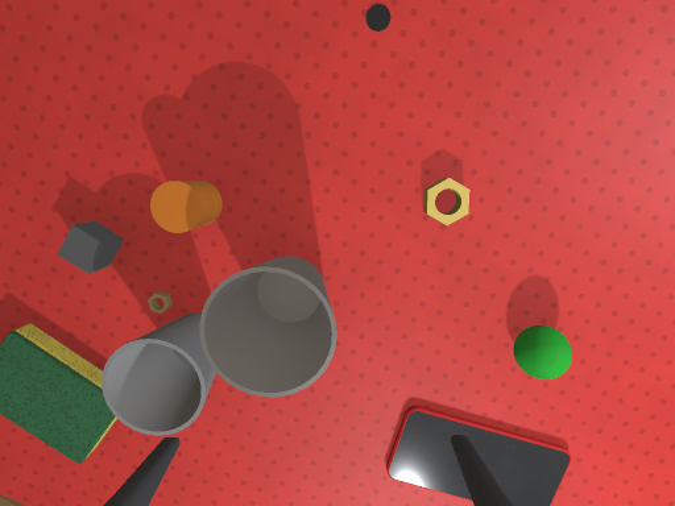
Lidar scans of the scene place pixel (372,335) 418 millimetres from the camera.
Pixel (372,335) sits 418 millimetres from the camera.
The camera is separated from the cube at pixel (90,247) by 374 millimetres.
